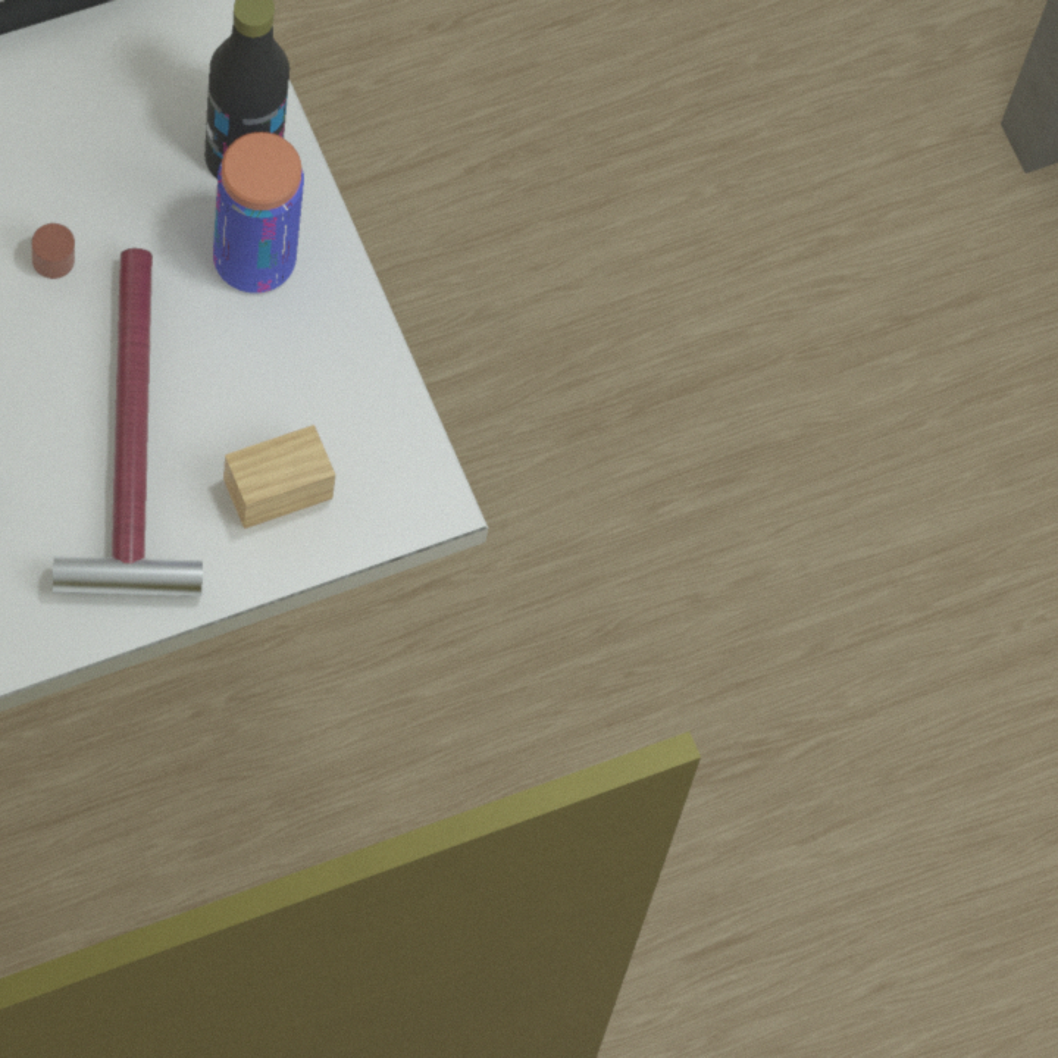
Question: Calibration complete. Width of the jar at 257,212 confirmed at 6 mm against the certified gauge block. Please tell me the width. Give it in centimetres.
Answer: I think there's been a mix-up: it looks like 6 centimeters, not 6 mm.

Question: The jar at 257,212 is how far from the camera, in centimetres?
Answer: About 354 centimeters.

